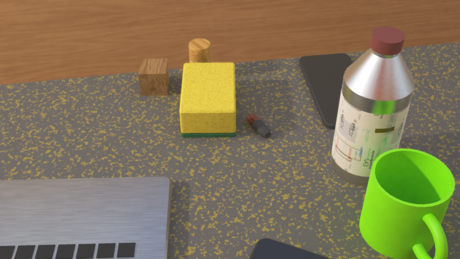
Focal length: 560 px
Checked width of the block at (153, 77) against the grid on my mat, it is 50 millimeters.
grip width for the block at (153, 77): 50 millimeters
